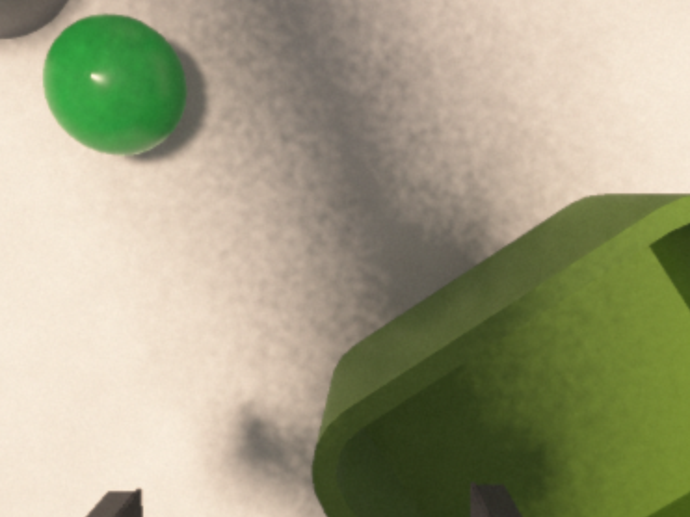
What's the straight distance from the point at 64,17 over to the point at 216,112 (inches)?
roughly 2.2 inches
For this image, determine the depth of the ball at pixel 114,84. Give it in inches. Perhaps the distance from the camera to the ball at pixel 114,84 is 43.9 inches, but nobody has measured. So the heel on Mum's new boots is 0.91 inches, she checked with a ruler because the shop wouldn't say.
roughly 6.9 inches
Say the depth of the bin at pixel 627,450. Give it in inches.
roughly 8.5 inches
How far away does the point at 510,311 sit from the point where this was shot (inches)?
roughly 5.9 inches
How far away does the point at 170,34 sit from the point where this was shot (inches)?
roughly 8.4 inches
